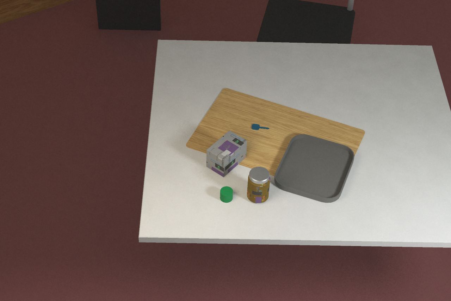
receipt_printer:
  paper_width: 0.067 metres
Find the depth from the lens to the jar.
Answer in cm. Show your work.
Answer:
Actual size ≈ 6.5 cm
Edges: (247, 184), (269, 186)
Apparent size = √((269 − 247)² + (186 − 184)²) = 22 px
Focal length ≈ 800 px
Distance = focal length × actual size ÷ apparent size = 800 × 6.5 ÷ 22 = 236.4 cm
